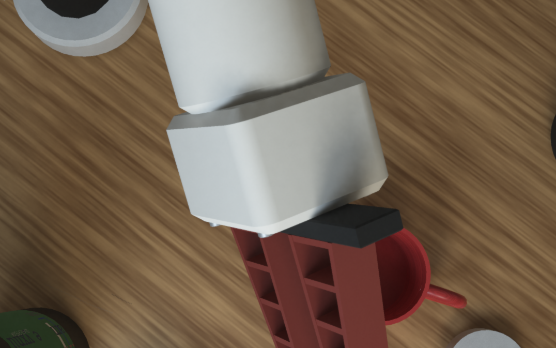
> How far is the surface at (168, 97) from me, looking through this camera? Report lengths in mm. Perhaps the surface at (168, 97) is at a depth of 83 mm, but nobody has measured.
609 mm
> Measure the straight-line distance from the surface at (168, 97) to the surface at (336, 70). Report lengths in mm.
143 mm
